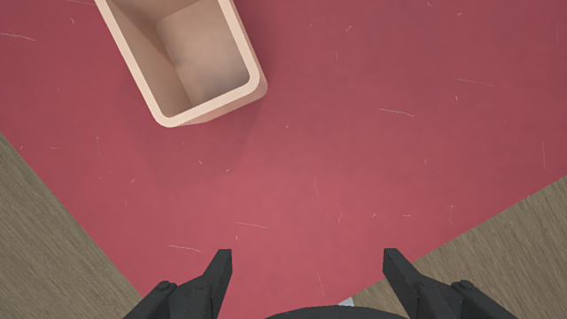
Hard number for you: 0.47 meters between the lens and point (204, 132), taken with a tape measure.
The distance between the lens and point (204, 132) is 0.47 meters.
